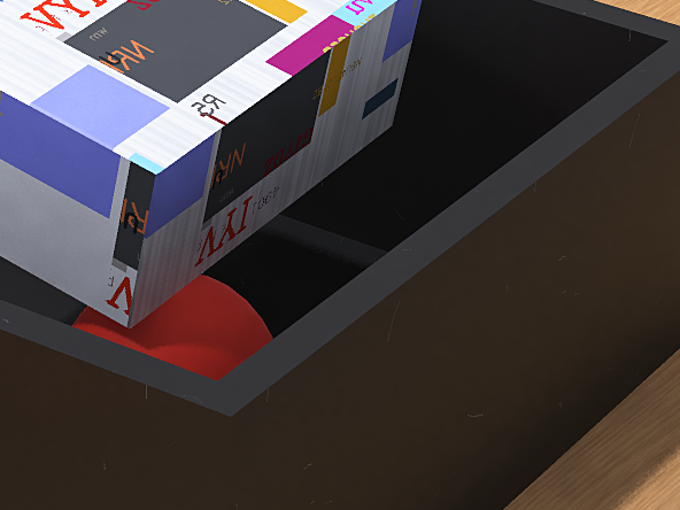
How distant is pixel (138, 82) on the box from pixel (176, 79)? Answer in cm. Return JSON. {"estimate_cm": 1.3}
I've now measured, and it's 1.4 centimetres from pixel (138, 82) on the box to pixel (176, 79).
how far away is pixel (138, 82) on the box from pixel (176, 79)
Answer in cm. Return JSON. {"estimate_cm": 1.4}
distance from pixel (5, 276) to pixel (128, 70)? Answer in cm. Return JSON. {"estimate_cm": 20.6}
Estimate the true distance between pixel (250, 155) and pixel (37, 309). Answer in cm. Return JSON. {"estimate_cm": 17.8}
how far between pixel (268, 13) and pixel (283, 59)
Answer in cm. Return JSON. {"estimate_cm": 2.9}
